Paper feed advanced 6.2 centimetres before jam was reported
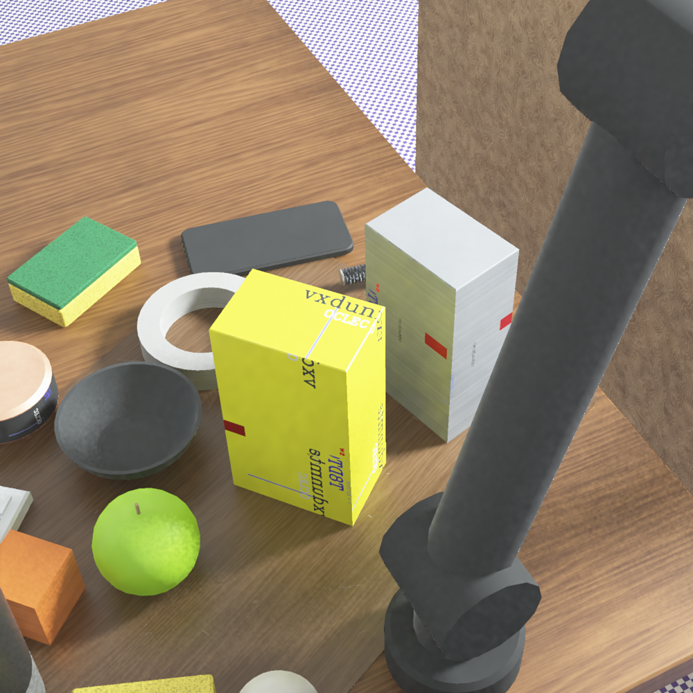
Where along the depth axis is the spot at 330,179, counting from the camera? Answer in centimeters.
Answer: 112.3 centimetres
